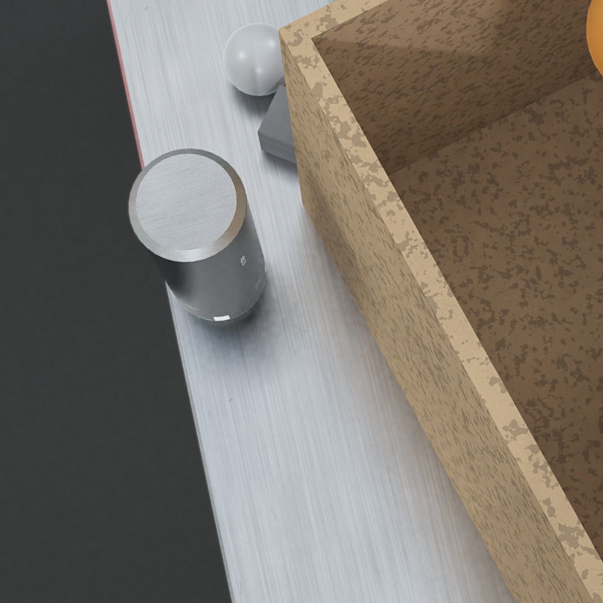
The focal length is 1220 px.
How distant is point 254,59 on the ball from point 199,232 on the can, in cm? 15.8 centimetres
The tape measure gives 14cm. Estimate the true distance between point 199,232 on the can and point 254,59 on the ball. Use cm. 14 centimetres
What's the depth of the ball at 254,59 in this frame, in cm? 58.4 centimetres
